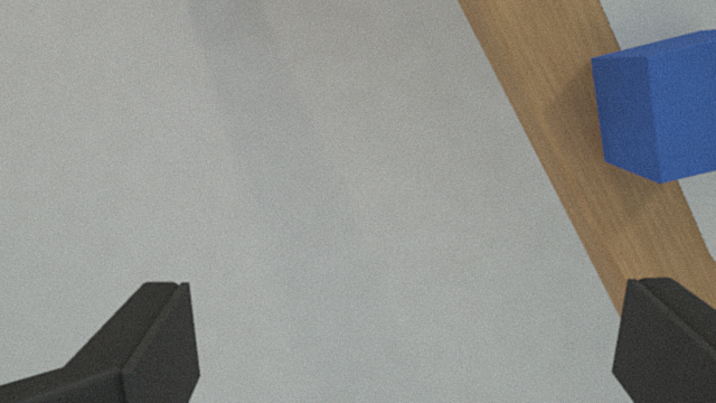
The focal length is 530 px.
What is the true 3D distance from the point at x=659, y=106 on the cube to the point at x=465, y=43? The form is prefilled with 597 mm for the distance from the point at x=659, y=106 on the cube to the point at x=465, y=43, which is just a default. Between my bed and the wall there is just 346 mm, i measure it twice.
roughly 716 mm
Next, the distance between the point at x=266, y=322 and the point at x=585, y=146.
roughly 830 mm
